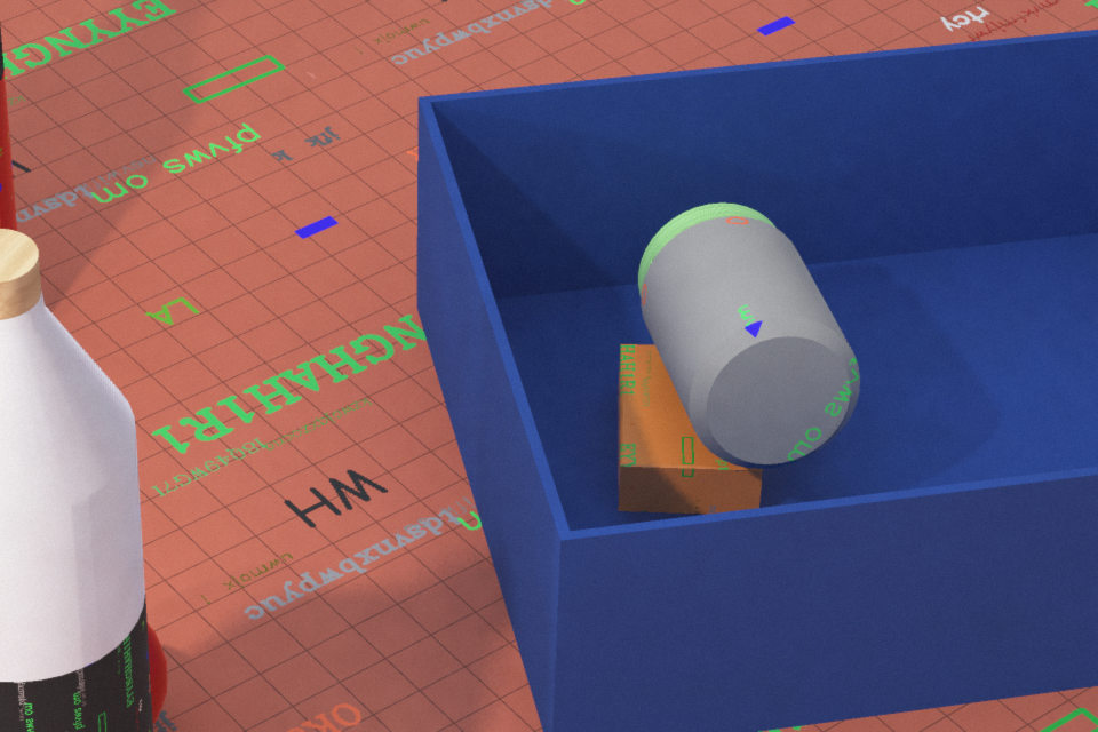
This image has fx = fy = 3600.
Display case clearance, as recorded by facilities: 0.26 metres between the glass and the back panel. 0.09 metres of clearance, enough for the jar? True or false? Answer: True.
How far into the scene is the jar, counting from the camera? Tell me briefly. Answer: Roughly 1.5 metres.
